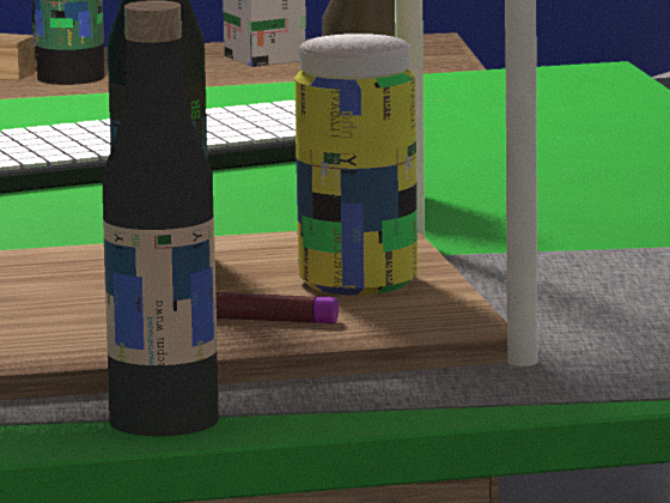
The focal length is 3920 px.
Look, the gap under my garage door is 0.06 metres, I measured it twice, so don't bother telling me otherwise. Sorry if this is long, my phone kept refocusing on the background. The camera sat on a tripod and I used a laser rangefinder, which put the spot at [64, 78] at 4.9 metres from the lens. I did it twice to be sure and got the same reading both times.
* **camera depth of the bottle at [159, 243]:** 2.35 metres
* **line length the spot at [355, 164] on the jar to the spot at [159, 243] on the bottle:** 0.29 metres
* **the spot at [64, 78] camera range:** 4.9 metres
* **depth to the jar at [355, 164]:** 2.6 metres
